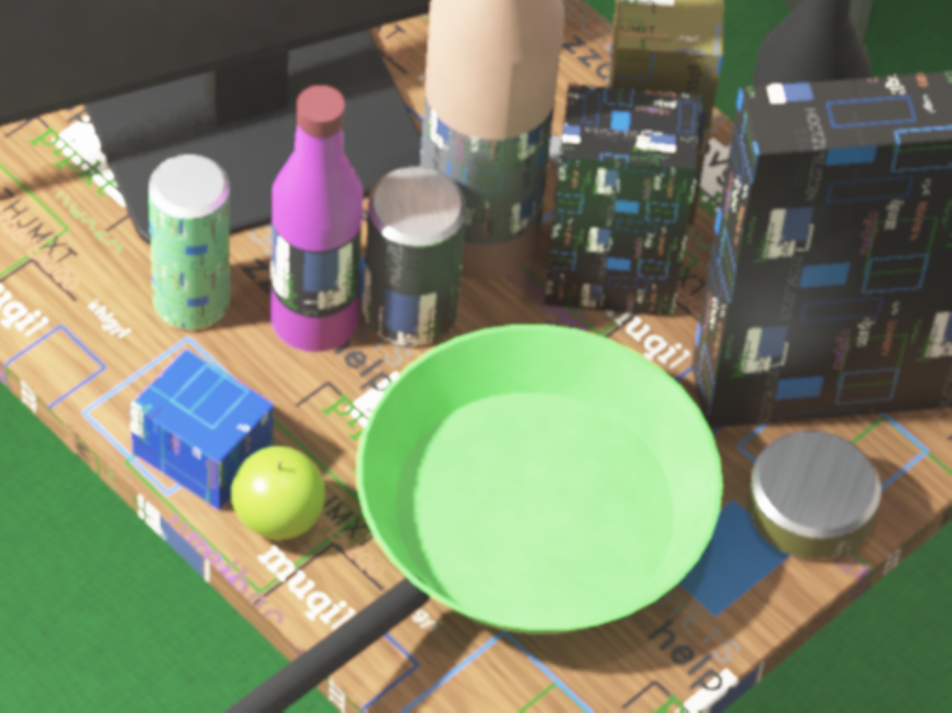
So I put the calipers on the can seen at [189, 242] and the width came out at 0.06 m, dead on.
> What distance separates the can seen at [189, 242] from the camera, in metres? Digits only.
2.69
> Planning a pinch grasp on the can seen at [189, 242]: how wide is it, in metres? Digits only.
0.06
